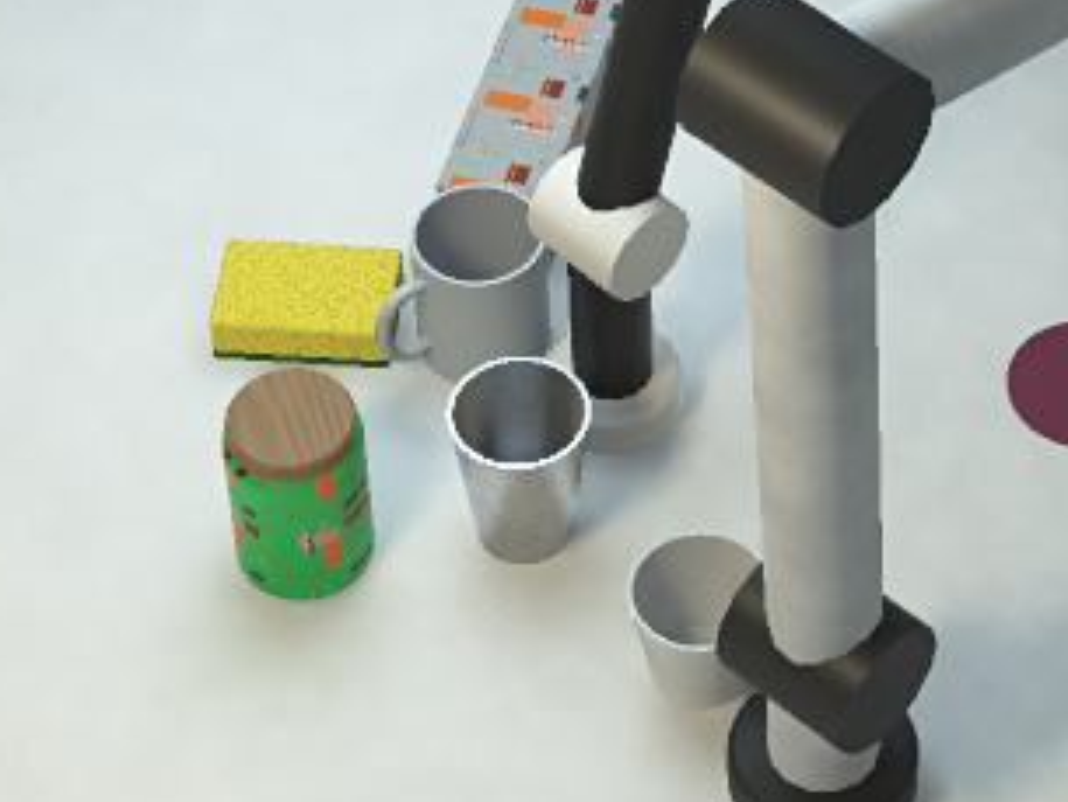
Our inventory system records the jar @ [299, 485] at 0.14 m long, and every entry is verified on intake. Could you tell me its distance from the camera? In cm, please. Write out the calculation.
True span = 14.0 cm (given)
Endpoints: (284, 369), (312, 598)
Apparent span = √((312 - 284)² + (598 - 369)²) = 231 px
Focal length ≈ 4190 px
Depth = focal length · true span / apparent span = 4190 · 14.0 / 231 = 253.9 cm
